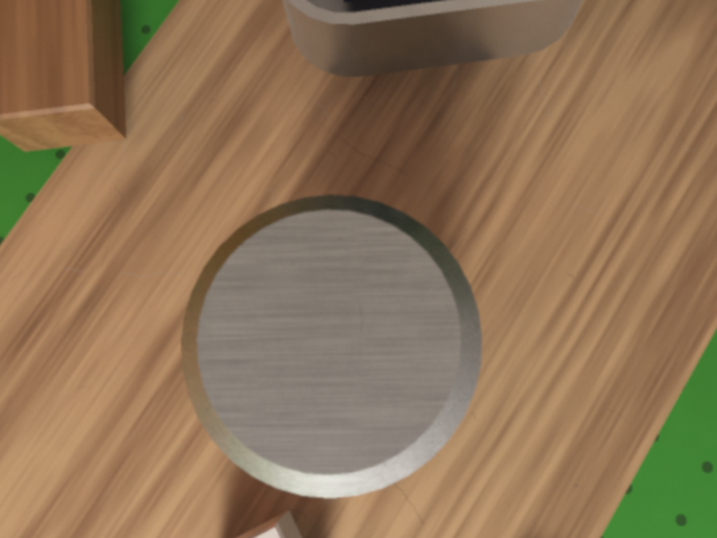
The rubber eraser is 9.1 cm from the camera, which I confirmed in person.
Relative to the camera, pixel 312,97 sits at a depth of 27.2 cm.
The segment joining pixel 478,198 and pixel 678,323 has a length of 8.3 cm.
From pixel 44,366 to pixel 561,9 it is 22.5 cm.
